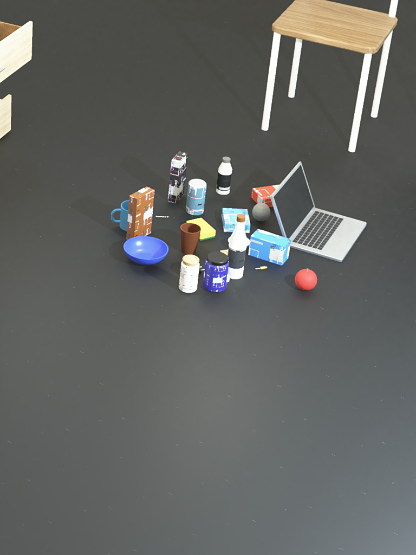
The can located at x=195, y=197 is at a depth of 4.85 meters.
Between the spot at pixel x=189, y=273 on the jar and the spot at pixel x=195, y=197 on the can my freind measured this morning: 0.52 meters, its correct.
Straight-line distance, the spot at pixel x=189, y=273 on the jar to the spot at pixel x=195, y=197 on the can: 0.52 meters.
